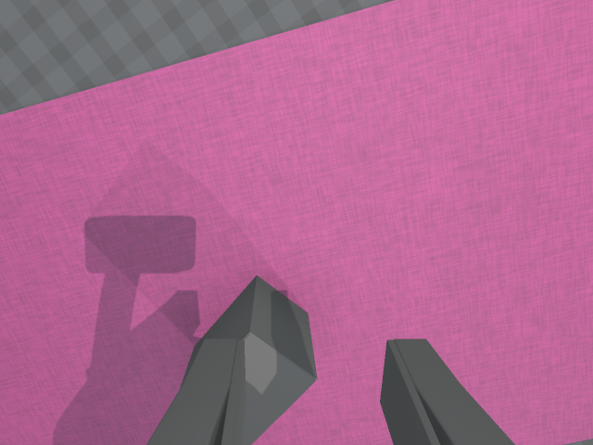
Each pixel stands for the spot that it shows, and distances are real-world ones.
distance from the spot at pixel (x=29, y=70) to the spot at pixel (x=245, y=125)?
125 mm

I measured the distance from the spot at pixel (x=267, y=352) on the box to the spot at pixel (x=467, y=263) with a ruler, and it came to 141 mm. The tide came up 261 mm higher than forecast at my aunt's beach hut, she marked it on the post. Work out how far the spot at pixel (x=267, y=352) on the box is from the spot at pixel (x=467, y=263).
141 mm

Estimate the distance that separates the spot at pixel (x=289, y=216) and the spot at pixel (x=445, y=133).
100 mm

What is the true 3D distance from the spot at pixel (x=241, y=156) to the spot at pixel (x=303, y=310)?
105 mm

